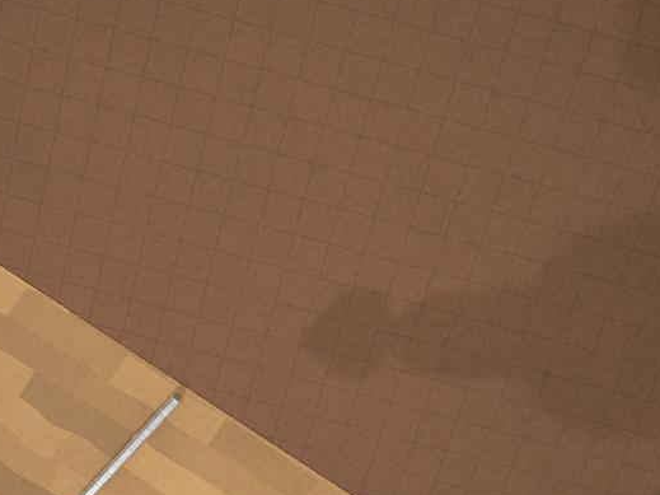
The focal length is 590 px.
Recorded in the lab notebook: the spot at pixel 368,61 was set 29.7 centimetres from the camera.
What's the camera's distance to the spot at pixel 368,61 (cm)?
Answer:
29.7
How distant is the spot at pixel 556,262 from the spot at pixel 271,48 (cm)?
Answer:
18.1
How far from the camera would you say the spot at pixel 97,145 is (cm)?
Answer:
29
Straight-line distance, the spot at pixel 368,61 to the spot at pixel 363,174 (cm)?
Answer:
5.5
